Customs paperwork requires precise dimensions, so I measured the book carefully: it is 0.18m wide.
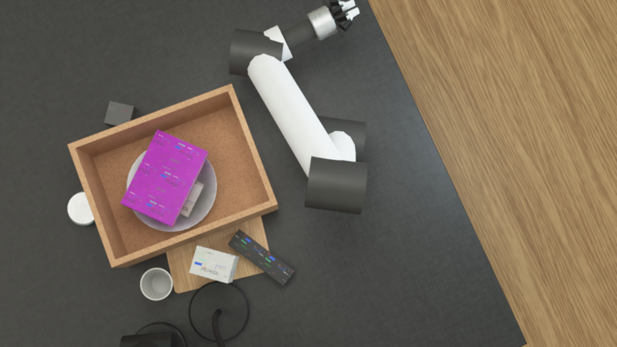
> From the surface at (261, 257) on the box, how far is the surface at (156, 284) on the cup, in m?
0.35
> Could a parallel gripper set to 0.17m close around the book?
No
